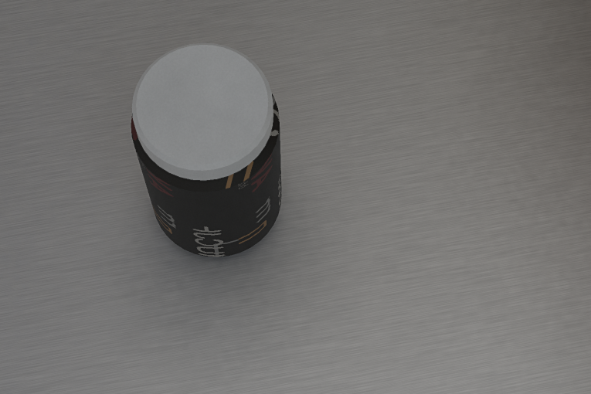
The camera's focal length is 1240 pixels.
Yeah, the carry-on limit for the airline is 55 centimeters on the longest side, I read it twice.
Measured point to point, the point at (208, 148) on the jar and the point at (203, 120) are 1.3 centimeters apart.
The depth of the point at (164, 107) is 53.3 centimeters.
